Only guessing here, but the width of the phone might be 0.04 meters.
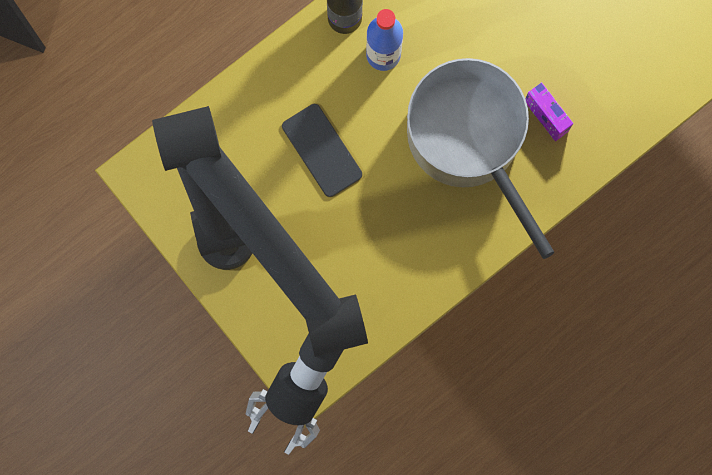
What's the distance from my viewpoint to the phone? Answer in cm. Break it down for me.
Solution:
Real size ≈ 7.4 cm
Opposite edges: (303, 162), (340, 138)
Apparent size = √((340 − 303)² + (162 − 138)²) = 44 px
Focal length ≈ 1780 px
Distance = focal length × real size ÷ apparent size = 1780 × 7.4 ÷ 44 = 299.4 cm
